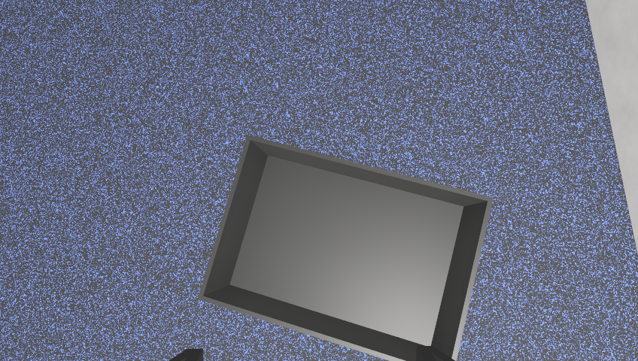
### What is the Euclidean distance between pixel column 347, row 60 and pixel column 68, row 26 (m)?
Somewhere around 0.328 m.

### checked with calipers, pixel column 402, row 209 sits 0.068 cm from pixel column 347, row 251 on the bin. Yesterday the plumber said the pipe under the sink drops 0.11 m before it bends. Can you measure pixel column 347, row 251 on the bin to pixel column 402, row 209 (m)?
It looks closer to 0.068 m, so I'd double-check that 0.068 cm.

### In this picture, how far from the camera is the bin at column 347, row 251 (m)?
Roughly 0.367 m from the viewpoint.

